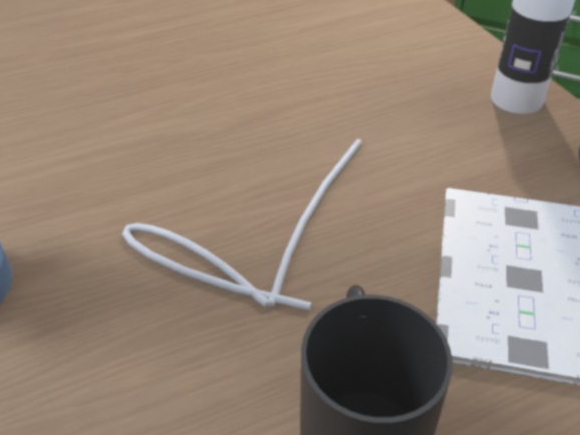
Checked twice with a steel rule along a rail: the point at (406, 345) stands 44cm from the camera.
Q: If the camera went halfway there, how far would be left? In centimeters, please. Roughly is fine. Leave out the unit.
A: 22
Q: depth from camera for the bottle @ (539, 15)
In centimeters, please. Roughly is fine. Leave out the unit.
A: 67
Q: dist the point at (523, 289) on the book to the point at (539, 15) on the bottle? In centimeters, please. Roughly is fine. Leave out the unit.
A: 30
